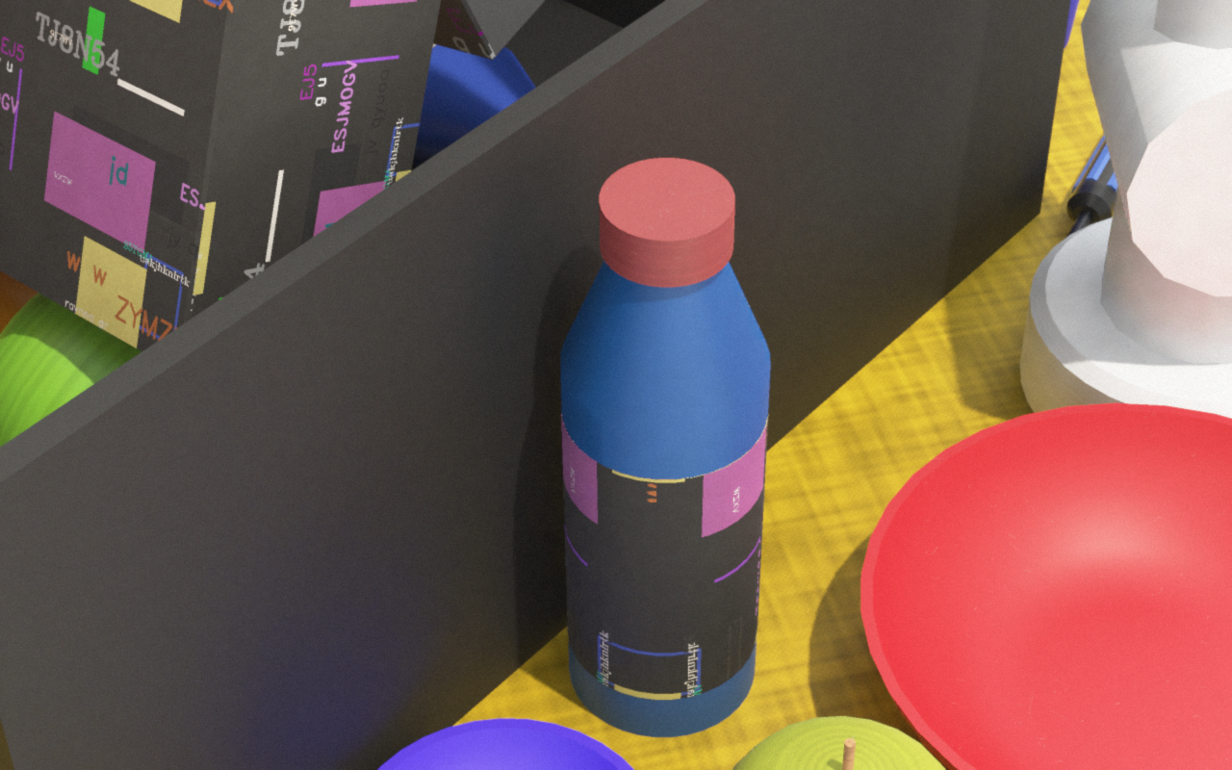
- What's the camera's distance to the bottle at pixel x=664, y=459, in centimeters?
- 54.5 cm
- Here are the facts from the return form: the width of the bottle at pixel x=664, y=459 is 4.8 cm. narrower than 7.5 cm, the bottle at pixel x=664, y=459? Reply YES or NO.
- YES
